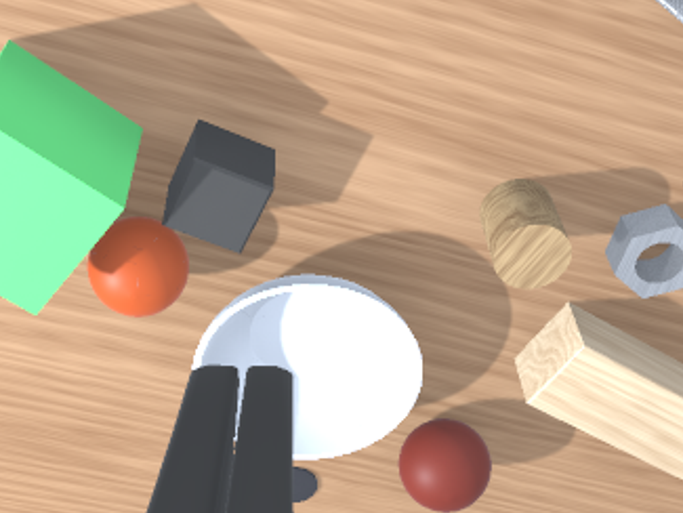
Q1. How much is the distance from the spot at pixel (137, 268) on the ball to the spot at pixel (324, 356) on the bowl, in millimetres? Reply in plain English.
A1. Roughly 108mm in a straight line.

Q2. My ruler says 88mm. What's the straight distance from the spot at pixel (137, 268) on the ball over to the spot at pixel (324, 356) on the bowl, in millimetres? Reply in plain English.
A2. 88mm

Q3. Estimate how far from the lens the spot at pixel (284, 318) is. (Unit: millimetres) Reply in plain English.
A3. That's 372mm.

